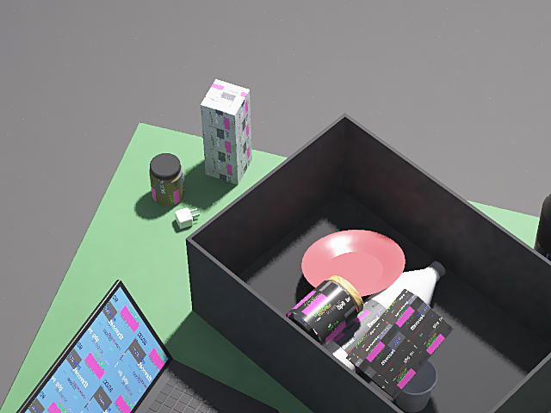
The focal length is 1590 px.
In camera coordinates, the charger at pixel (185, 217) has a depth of 3 meters.
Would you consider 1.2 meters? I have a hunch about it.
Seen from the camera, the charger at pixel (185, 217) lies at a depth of 3 meters.
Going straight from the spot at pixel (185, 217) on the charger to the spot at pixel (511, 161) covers 1.2 meters.
